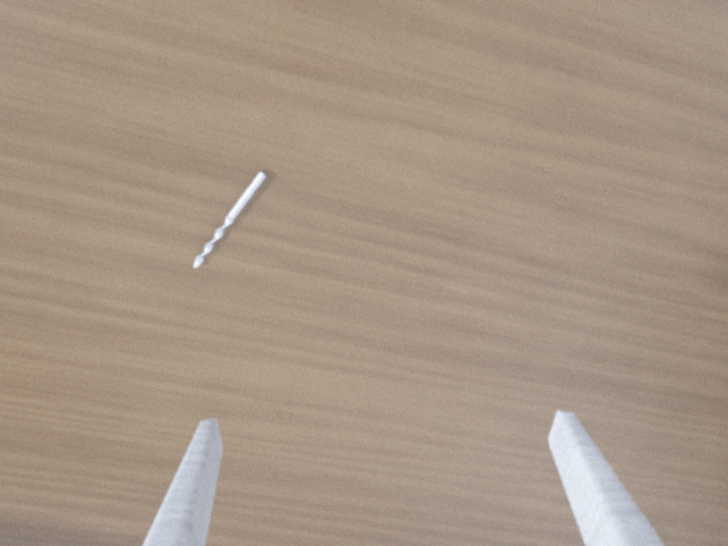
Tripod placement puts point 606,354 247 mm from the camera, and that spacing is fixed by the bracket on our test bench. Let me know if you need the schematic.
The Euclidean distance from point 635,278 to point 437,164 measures 97 mm.
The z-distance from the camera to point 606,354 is 247 mm.
